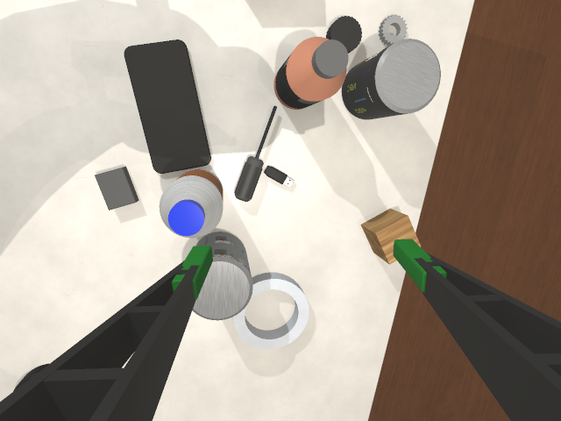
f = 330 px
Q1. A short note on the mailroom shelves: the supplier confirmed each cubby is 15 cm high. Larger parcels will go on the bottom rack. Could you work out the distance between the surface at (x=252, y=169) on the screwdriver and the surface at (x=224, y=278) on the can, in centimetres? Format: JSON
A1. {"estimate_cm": 14.4}

